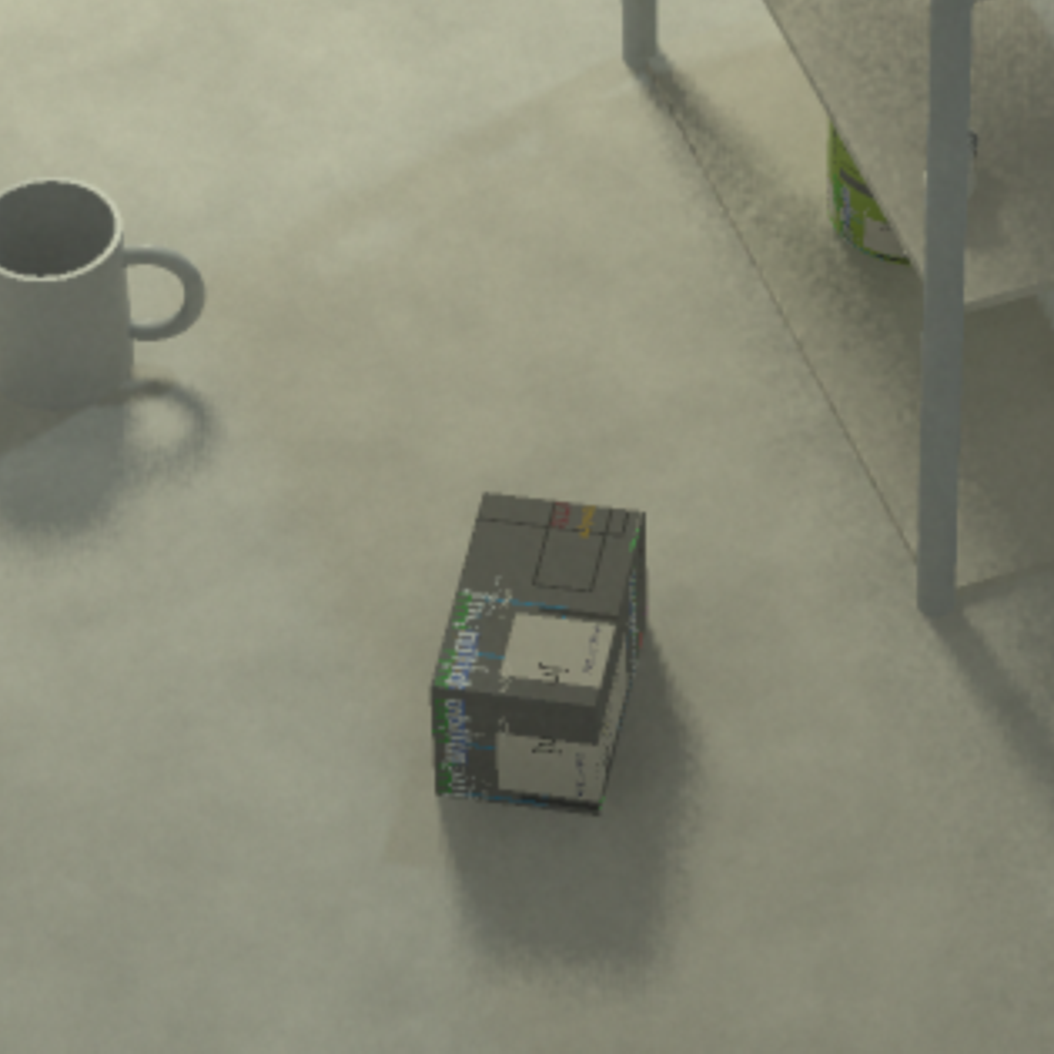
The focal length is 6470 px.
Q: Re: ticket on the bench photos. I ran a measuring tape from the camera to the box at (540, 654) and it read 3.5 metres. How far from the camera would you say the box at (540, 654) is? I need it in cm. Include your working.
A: Distance = 350.0 cm (from the question)
So the depth is 350.0 cm.
